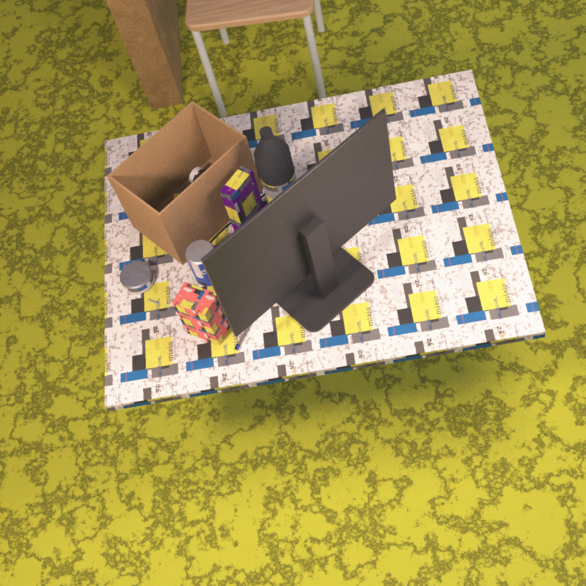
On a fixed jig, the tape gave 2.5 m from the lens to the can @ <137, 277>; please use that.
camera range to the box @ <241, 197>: 2.4 m
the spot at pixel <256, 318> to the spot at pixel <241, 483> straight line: 0.8 m
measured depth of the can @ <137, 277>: 2.5 m
